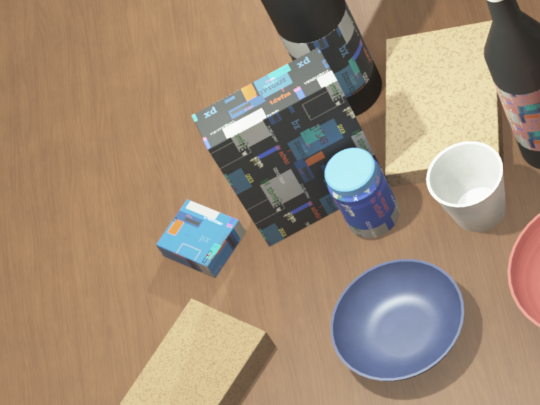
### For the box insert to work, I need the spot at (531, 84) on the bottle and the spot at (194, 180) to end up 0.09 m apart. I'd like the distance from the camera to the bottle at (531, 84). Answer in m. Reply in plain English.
The camera is separated from the bottle at (531, 84) by 1.95 m.

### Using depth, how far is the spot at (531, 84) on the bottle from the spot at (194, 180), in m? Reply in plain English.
Going straight from the spot at (531, 84) on the bottle to the spot at (194, 180) covers 0.49 m.

